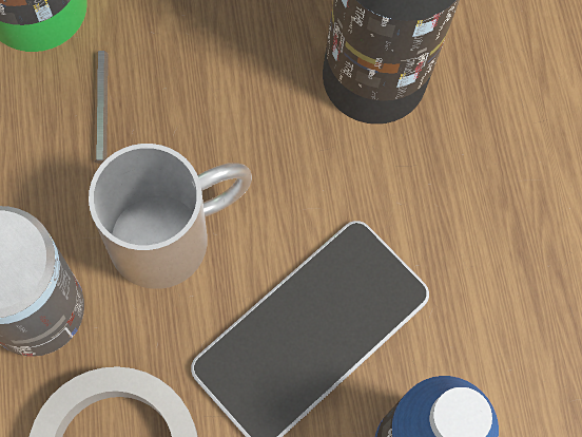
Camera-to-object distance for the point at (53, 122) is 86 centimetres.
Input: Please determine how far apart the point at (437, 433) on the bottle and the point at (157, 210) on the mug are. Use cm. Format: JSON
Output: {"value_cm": 31.2}
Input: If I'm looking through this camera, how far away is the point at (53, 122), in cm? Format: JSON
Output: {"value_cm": 86}
